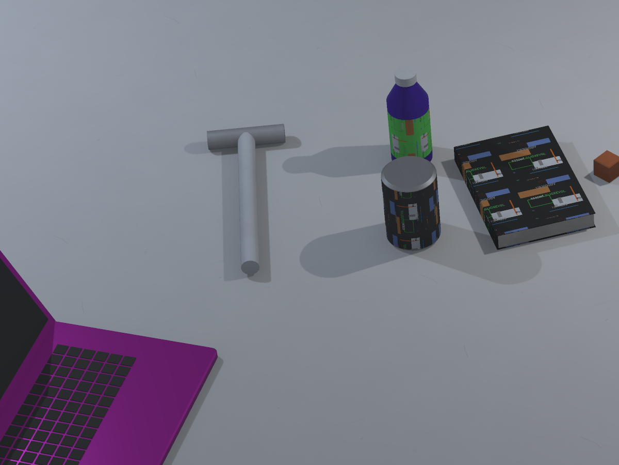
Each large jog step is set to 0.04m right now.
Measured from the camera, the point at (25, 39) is 3.69m away.
